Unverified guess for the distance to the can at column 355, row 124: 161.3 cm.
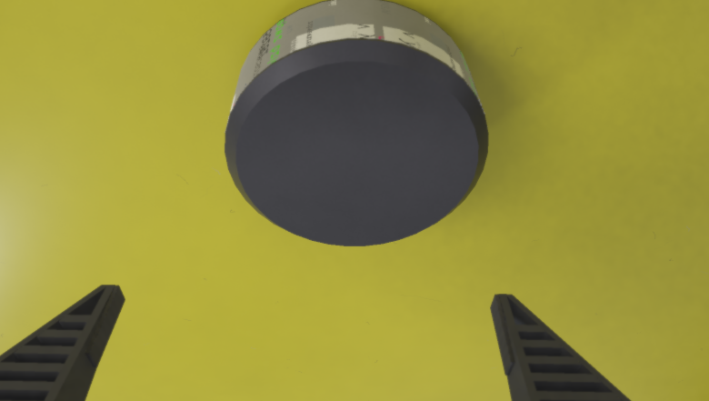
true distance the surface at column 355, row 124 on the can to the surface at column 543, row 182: 10.6 cm
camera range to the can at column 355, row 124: 15.1 cm
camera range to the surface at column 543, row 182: 21.8 cm
